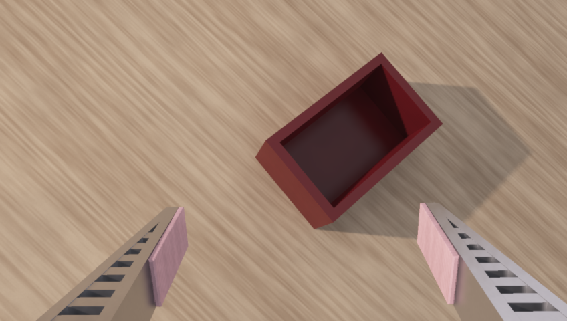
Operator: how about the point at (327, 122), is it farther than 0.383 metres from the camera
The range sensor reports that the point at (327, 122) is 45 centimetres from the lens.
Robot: Yep
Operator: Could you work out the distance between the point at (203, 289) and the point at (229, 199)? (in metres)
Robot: It comes to 0.082 metres.
